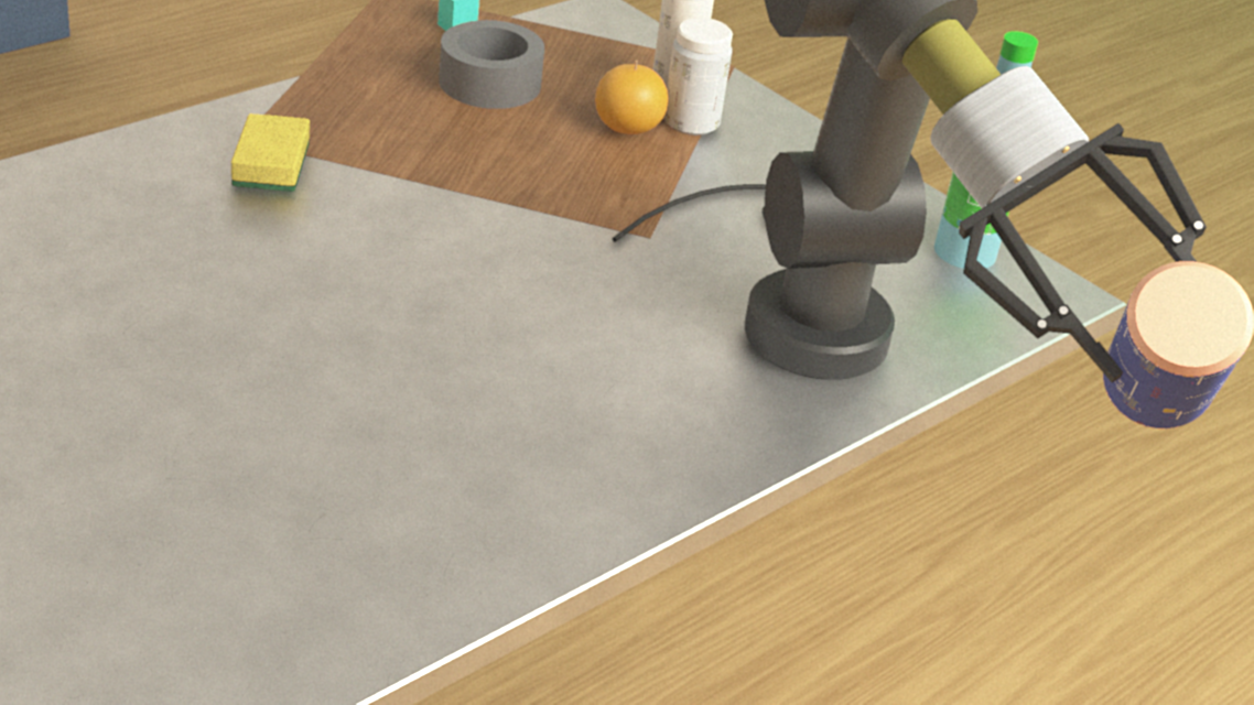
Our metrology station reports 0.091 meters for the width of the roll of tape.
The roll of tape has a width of 0.091 meters.
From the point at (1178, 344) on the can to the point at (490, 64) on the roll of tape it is 0.848 meters.
